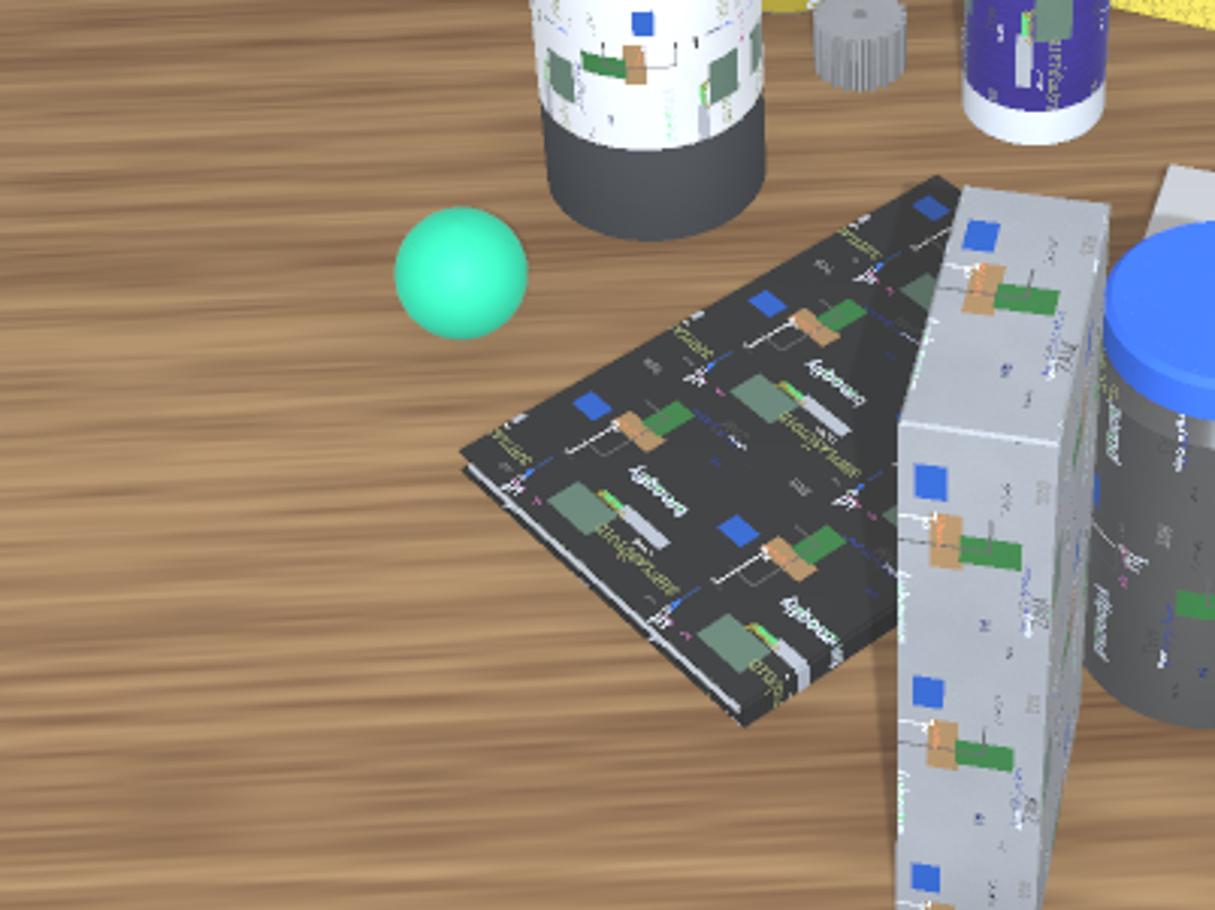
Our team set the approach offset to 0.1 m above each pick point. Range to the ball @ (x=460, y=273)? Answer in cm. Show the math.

True size ≈ 4.2 cm
Endpoints: (394, 273), (527, 273)
Size in the image = 527 - 394 = 133 px
Focal length ≈ 3050 px
Depth = focal length * true size / size in the image = 3050 * 4.2 / 133 = 96.3 cm
